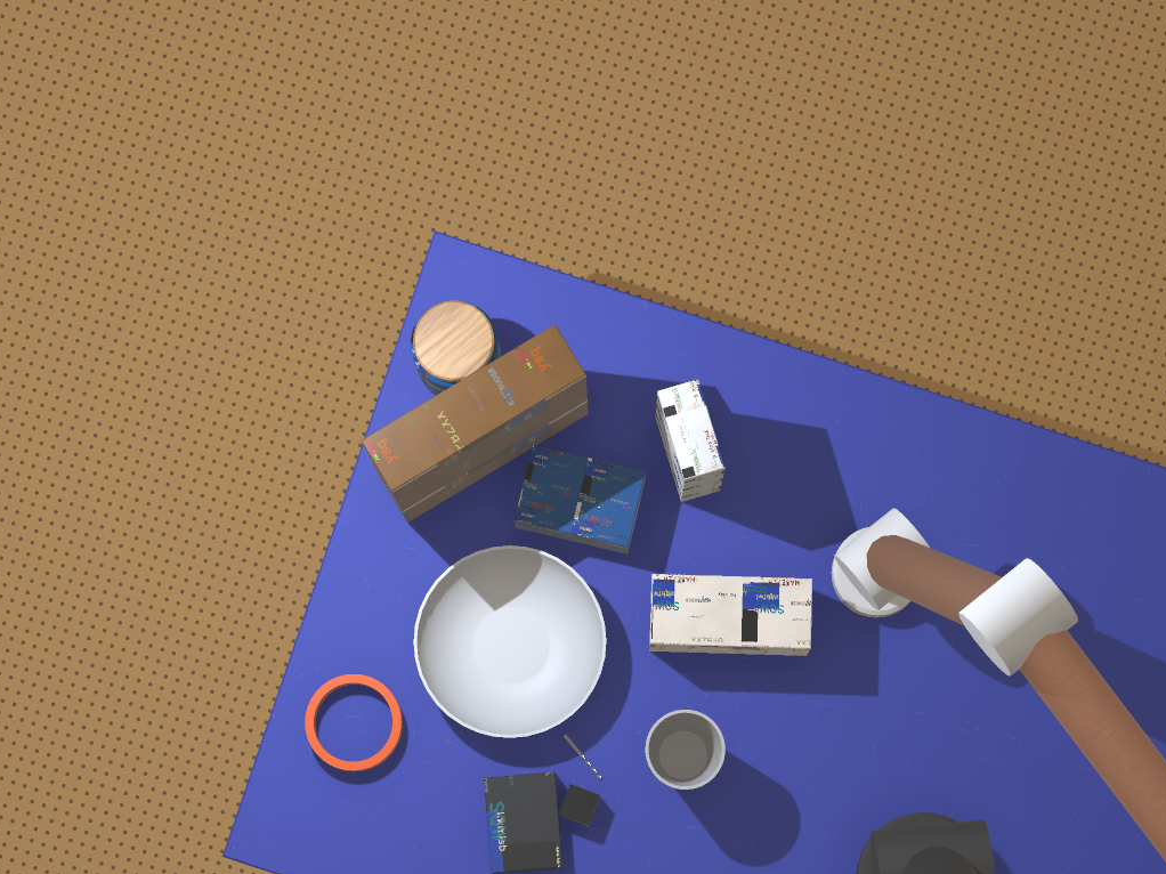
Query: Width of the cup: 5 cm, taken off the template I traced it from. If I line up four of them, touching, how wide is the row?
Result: Going by the figure you gave, it's 20 cm.
